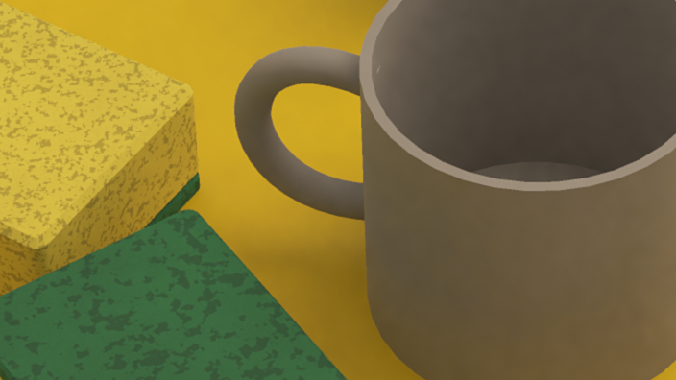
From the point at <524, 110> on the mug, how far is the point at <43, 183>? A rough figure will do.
Around 13 cm, point to point.
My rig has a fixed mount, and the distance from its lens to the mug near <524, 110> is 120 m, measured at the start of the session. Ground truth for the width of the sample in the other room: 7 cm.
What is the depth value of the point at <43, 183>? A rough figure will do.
Depth: 114 cm.
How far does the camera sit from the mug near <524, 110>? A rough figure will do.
Roughly 118 cm. The 120 m figure must have the wrong number or unit.
